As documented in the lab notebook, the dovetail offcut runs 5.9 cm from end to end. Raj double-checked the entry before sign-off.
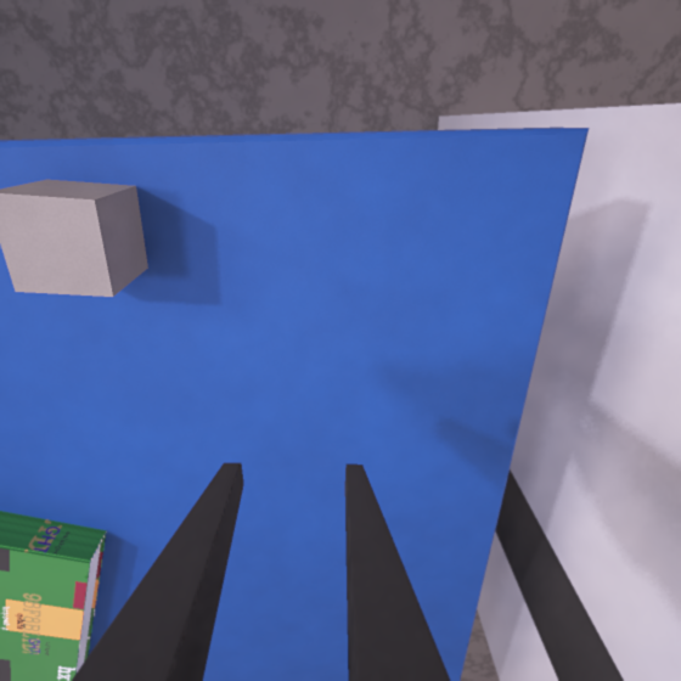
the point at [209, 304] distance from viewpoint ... 18.4 cm.
